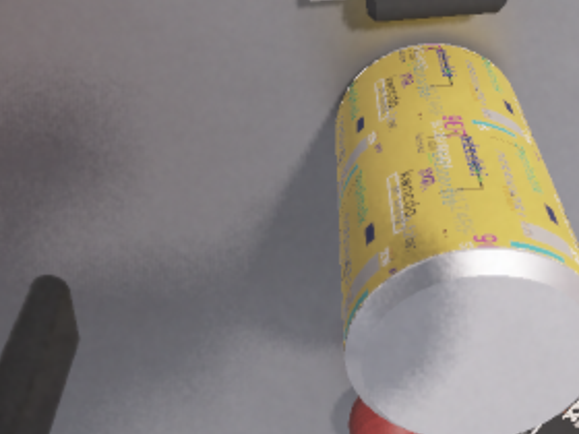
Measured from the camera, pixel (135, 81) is 30cm away.
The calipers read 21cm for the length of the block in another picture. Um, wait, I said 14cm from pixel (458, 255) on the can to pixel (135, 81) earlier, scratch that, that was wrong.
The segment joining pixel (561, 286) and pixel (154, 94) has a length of 17cm.
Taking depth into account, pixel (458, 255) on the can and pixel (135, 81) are 15cm apart.
